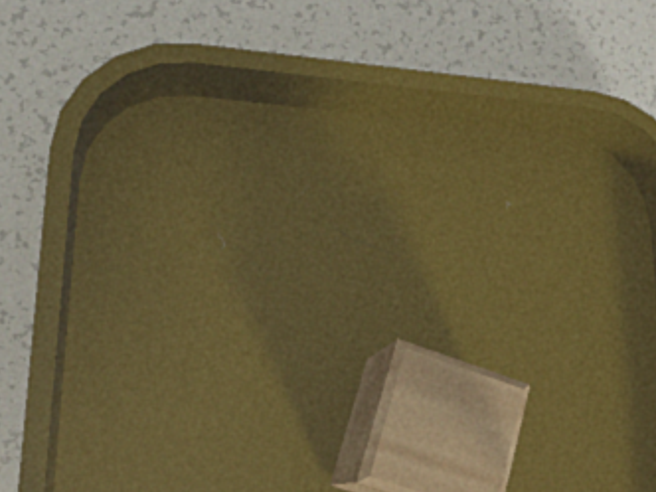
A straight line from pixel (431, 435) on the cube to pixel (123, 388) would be 2 inches long.
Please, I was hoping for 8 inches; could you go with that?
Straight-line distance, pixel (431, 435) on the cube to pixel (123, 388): 2 inches.
